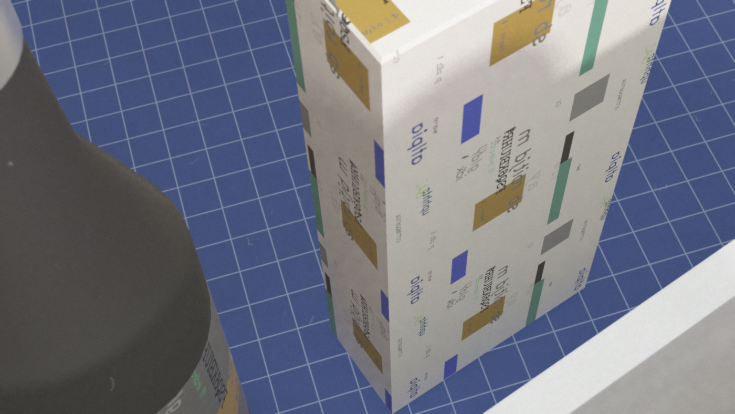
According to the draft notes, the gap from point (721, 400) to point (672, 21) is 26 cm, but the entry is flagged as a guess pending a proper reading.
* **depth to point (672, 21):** 45 cm
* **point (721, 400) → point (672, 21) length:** 21.4 cm
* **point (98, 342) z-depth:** 21.8 cm
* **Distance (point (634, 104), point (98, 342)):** 15.5 cm
